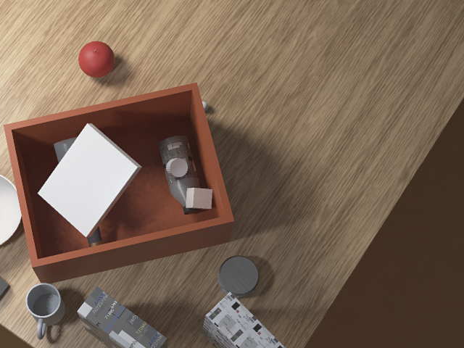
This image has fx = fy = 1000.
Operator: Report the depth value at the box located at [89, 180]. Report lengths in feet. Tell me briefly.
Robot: Depth: 6.4 ft.
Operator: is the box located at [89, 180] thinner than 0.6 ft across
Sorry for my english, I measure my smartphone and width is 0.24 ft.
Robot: Yes
